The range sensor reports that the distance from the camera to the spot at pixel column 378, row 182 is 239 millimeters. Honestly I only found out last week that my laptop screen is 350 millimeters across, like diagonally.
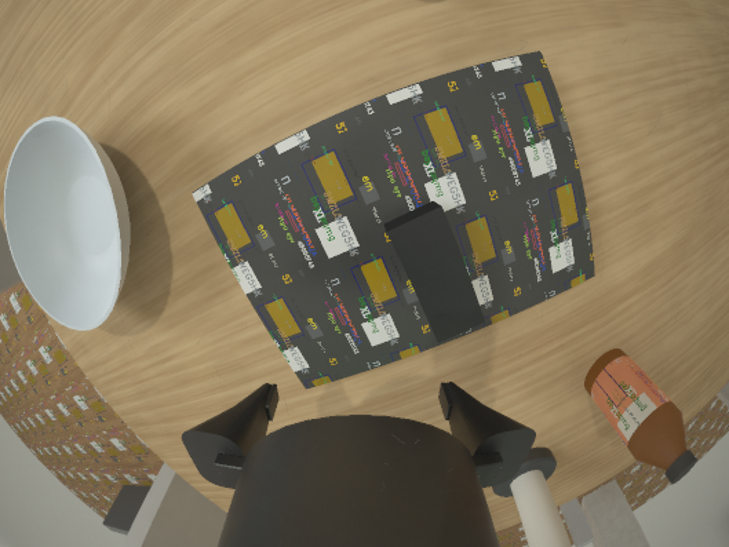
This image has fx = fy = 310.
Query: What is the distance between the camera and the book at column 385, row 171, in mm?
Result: That's 236 millimeters.
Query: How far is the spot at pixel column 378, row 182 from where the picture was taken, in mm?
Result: The camera is 239 millimeters from the spot at pixel column 378, row 182.
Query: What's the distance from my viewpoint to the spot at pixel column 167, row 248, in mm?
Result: That's 285 millimeters.
